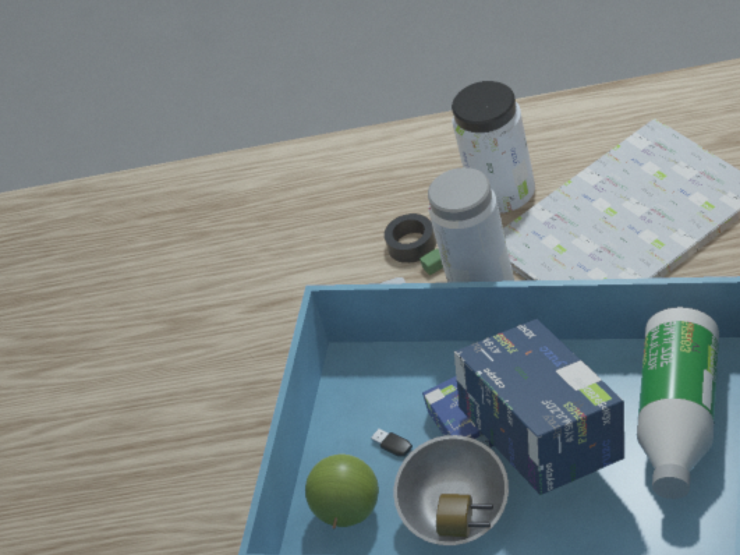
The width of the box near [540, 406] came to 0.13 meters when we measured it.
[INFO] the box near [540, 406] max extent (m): 0.19
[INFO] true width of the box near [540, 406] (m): 0.13
